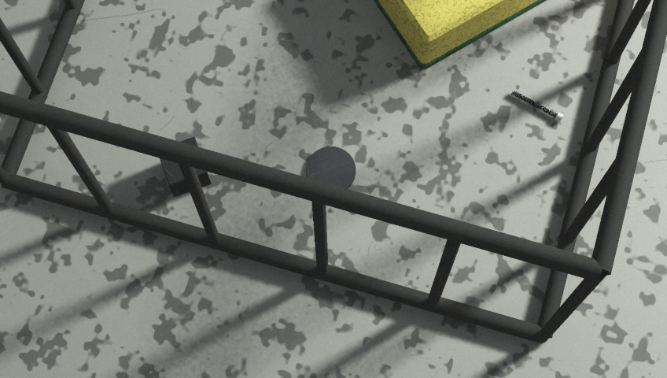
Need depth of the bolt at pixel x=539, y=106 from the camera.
Maybe 58.4 centimeters.

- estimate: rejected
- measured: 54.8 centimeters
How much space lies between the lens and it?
Depth: 54.8 centimeters.

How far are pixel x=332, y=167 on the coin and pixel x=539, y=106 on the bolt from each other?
I get 9.8 centimeters.

